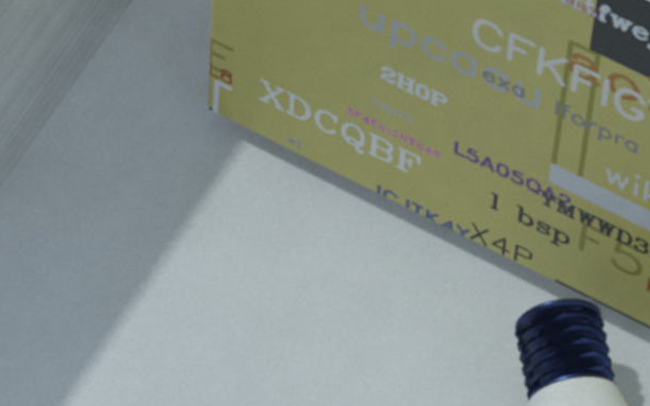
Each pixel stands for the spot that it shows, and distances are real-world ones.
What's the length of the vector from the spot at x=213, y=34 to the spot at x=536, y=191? That's roughly 70 mm.
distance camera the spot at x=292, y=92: 847 mm from the camera.
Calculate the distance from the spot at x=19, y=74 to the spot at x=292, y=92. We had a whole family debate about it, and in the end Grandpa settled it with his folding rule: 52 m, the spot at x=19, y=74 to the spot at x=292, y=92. I think there's been a mix-up: it looks like 52 mm, not 52 m.
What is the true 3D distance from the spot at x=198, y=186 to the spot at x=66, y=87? My estimate is 34 mm.
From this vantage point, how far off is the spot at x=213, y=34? Roughly 847 mm.
